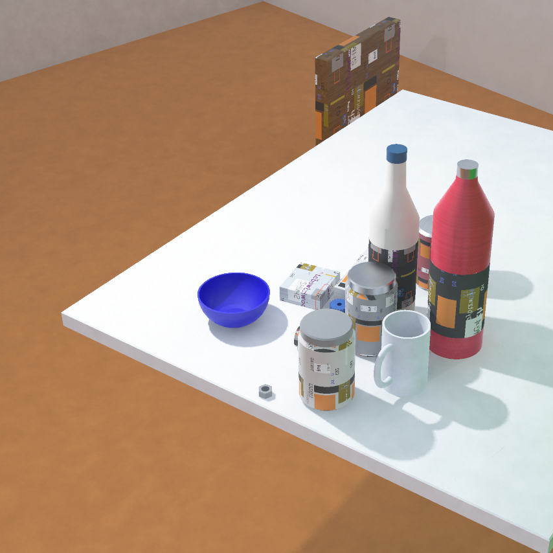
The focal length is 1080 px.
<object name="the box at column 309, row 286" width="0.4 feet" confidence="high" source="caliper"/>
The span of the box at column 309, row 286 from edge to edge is 0.4 feet.
